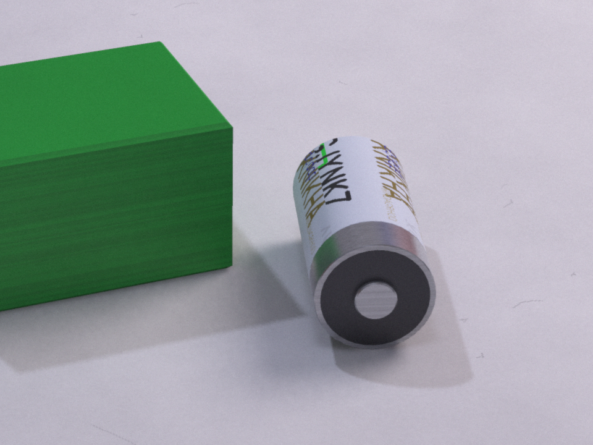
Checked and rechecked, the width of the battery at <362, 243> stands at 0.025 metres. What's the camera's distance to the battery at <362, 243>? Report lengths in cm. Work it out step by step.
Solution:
Real span ≈ 2.5 cm, as given
Edge pixels: (305, 257), (419, 227)
Span in pixels = √((419 − 305)² + (257 − 227)²) = 118 px
Focal length ≈ 2270 px
Distance from the camera = focal length × real span / span in pixels = 2270 × 2.5 / 118 = 48.1 cm
